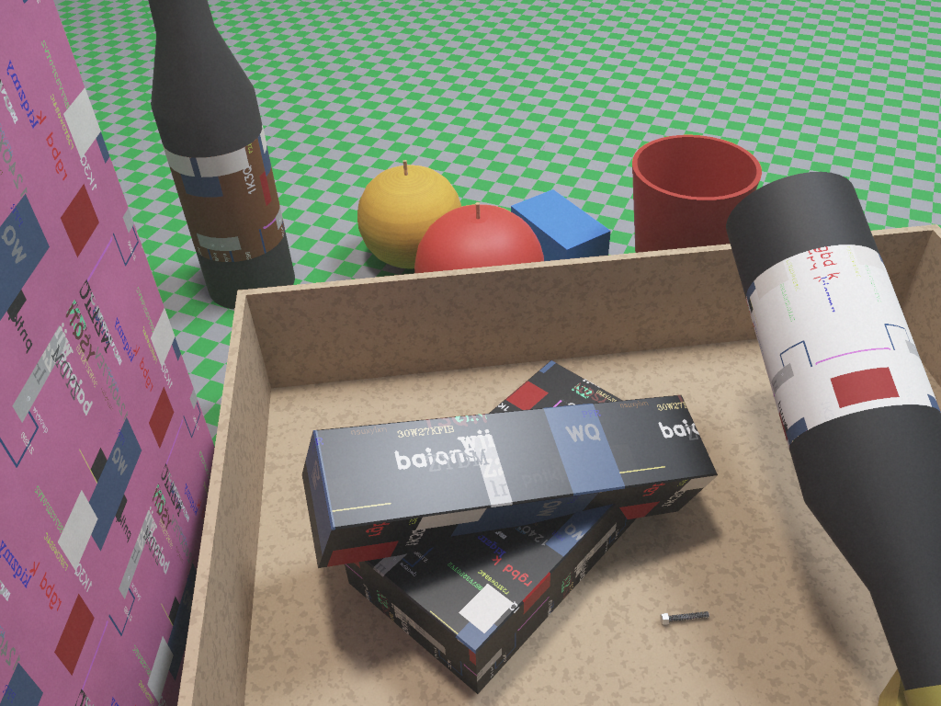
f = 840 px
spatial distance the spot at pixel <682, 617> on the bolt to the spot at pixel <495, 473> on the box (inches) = 4.4
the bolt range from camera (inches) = 15
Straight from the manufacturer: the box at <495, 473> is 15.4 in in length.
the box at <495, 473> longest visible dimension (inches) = 15.4
